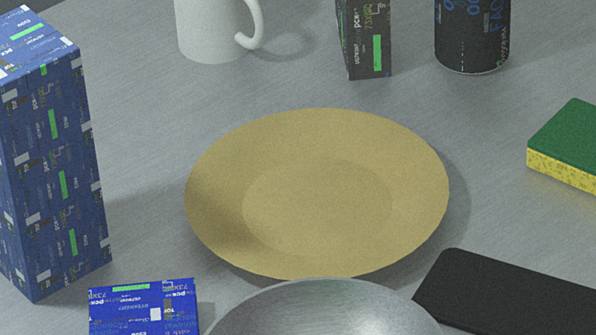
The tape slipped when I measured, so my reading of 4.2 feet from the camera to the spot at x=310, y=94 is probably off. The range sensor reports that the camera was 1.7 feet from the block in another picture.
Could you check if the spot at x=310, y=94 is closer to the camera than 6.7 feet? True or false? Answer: true
